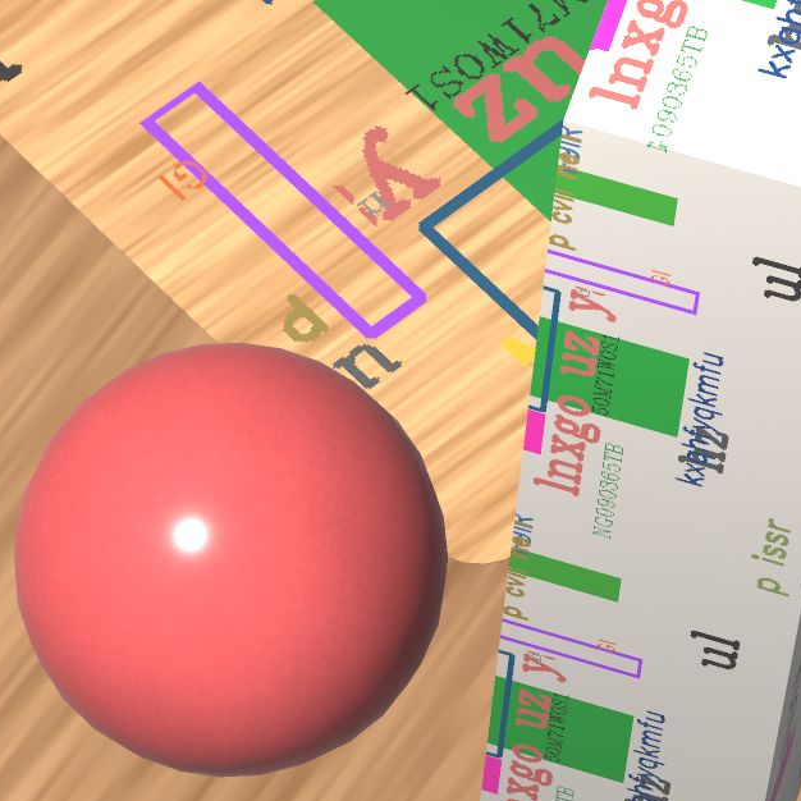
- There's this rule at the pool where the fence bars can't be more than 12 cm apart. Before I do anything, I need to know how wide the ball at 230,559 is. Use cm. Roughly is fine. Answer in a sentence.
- The width of the ball at 230,559 is 6 cm.
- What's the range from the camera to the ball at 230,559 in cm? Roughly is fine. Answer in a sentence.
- The depth of the ball at 230,559 is 91 cm.
